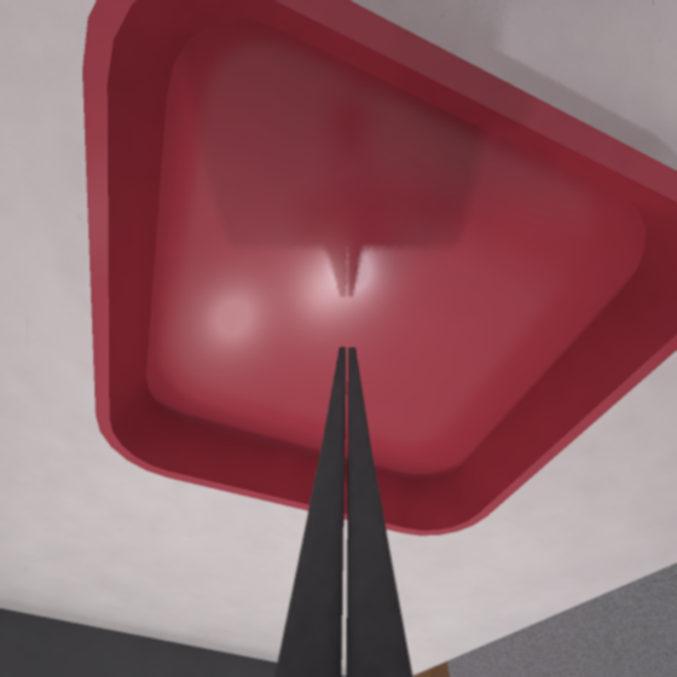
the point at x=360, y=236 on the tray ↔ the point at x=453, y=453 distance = 16.9 cm.
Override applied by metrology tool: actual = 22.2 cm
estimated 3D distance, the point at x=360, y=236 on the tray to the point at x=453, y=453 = 22.2 cm.
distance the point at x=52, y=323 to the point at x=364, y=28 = 27.8 cm.
